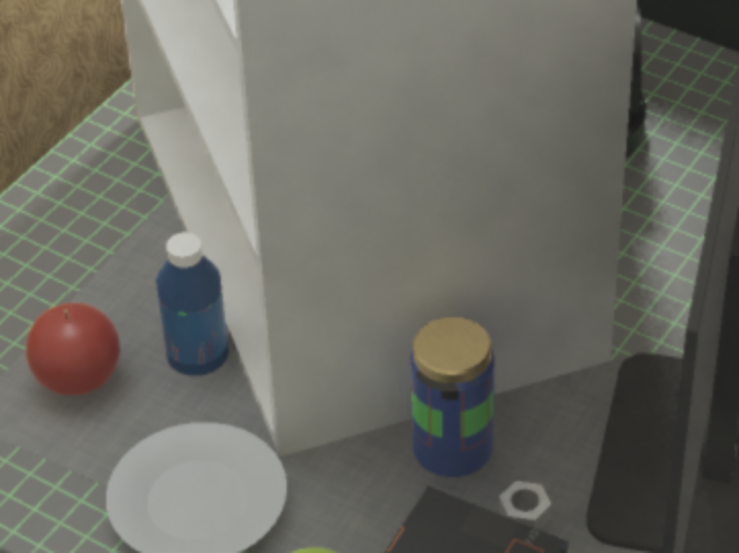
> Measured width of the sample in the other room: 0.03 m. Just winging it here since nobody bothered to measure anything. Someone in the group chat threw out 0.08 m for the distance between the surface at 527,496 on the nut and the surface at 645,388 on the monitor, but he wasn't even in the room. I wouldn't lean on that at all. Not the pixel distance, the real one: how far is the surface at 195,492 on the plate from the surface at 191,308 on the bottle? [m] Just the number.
0.16
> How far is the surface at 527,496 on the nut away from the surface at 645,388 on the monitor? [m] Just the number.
0.17
